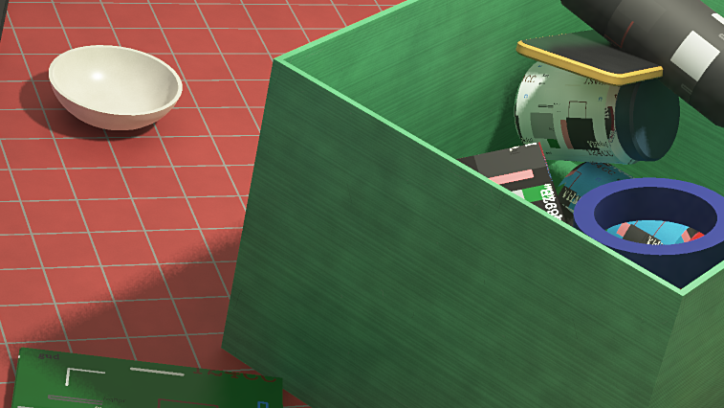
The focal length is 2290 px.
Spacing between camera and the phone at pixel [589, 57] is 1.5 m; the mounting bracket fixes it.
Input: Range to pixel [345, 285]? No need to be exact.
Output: 1.4 m
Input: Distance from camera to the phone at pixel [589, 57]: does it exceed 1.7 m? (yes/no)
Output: No
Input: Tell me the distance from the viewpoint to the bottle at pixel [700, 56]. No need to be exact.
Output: 1.5 m
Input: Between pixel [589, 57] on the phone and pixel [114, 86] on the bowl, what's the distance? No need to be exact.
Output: 0.4 m
